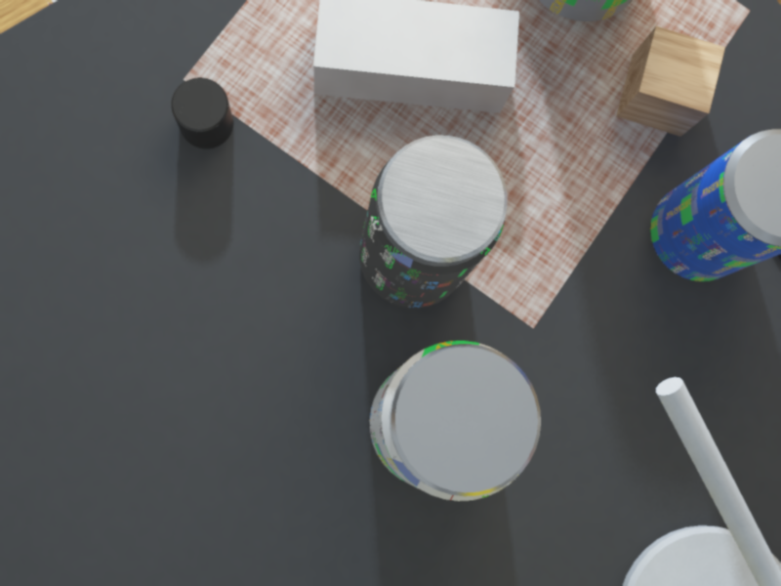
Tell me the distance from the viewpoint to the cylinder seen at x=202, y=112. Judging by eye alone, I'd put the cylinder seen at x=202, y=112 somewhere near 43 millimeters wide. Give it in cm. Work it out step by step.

Physical span ≈ 3.3 cm
Endpoints: (177, 121), (228, 104)
Apparent span = √((228 − 177)² + (121 − 104)²) = 54 px
Focal length ≈ 930 px
Depth = focal length × physical span / apparent span = 930 × 3.3 / 54 = 56.8 cm
